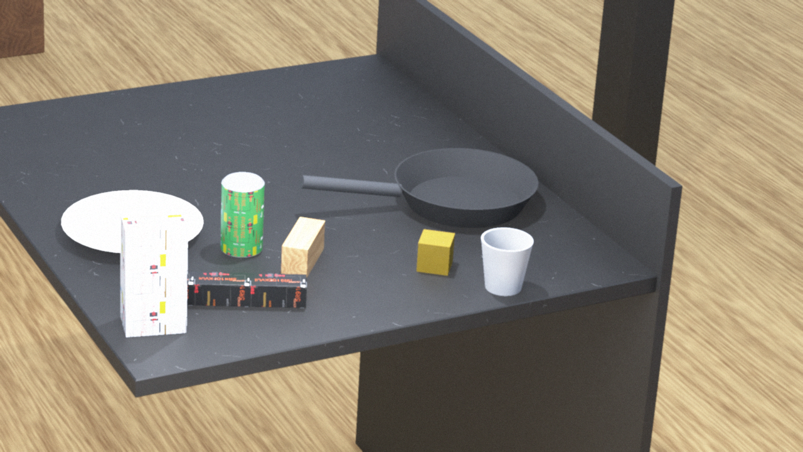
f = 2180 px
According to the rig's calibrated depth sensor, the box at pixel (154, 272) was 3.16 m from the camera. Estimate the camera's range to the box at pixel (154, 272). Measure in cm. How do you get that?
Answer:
Distance from the camera ≈ 316.0 cm (from the question)
No estimate is needed, so the answer is 316.0 cm.
